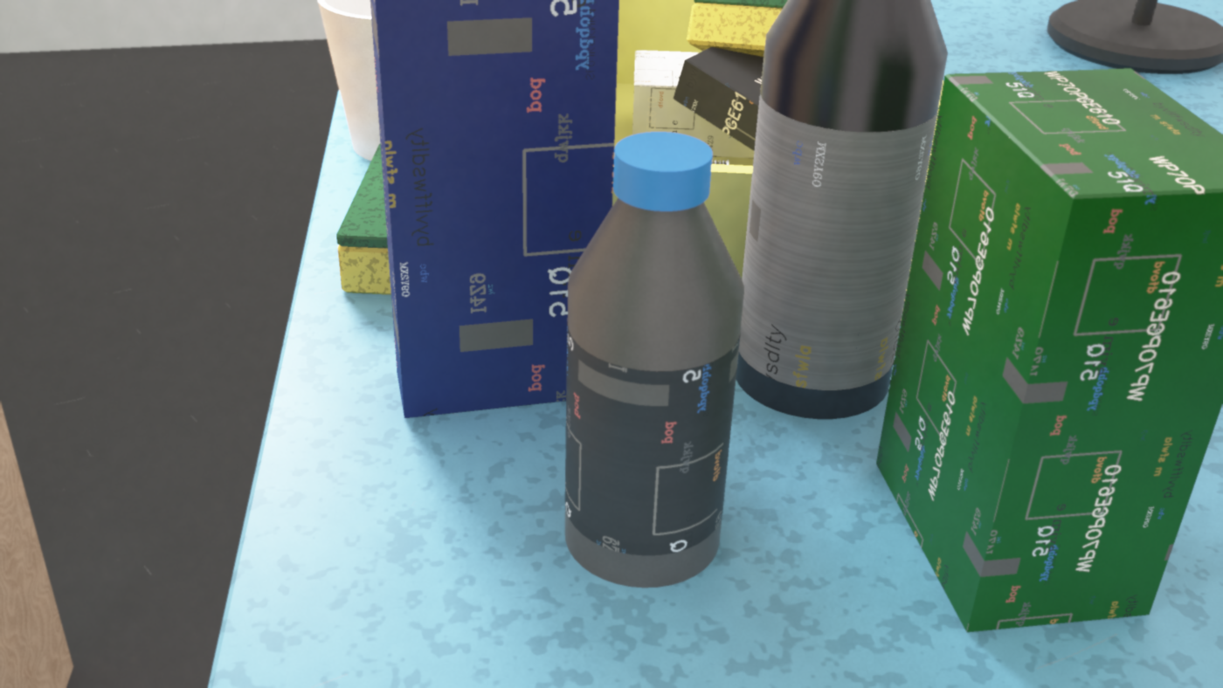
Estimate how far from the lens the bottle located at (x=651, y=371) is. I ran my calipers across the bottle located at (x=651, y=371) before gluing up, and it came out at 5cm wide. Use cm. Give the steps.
Physical span = 5.0 cm (given)
Opposite edges: (567, 357), (736, 361)
Apparent span = √((736 - 567)² + (361 - 357)²) = 169 px
Focal length ≈ 1280 px
Distance = focal length · physical span / apparent span = 1280 · 5.0 / 169 = 37.9 cm
